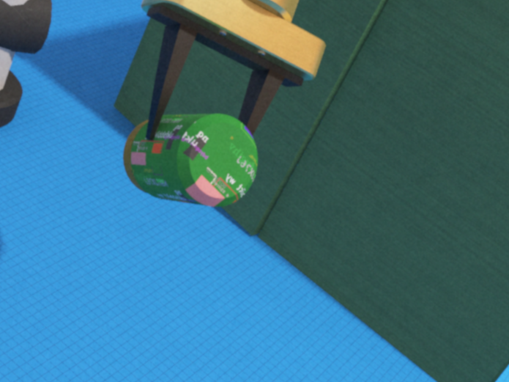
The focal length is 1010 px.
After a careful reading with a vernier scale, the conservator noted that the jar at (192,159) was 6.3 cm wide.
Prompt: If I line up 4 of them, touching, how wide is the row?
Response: 25.2 cm

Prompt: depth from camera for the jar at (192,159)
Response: 69.7 cm

